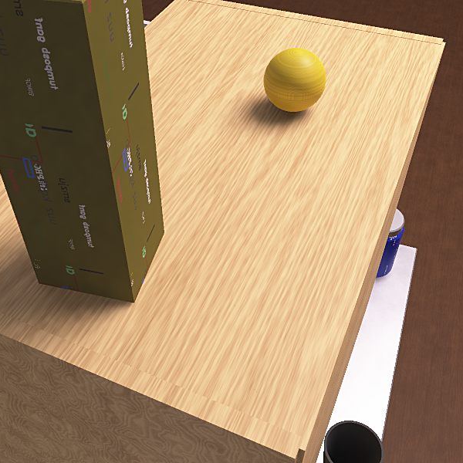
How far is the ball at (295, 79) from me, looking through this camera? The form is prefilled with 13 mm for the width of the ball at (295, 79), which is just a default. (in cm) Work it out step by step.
Real size ≈ 5.5 cm
Opposite edges: (272, 102), (317, 57)
Apparent size = √((317 - 272)² + (102 - 57)²) = 64 px
Focal length ≈ 580 px
Distance = focal length · real size / apparent size = 580 · 5.5 / 64 = 49.8 cm
